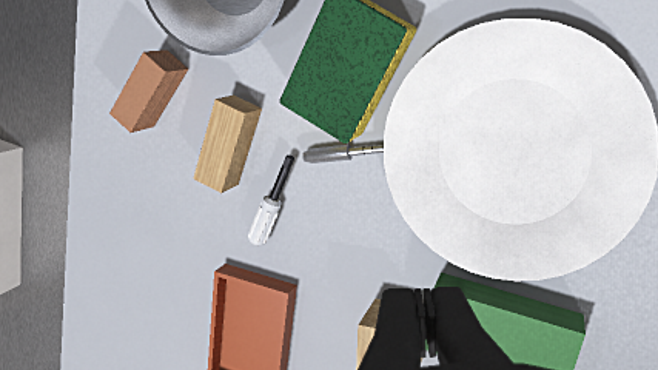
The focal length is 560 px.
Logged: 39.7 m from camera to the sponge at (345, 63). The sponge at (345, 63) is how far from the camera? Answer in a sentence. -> 39.7 m can't be right. It looks like about 39.7cm.
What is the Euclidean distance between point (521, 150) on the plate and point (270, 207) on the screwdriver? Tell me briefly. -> Estimated: 21cm.
